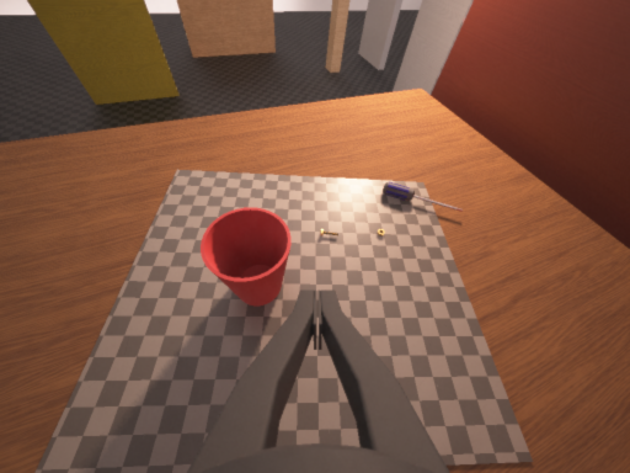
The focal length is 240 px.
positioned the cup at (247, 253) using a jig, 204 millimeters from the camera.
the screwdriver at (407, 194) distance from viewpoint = 276 millimeters
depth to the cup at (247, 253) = 204 millimeters
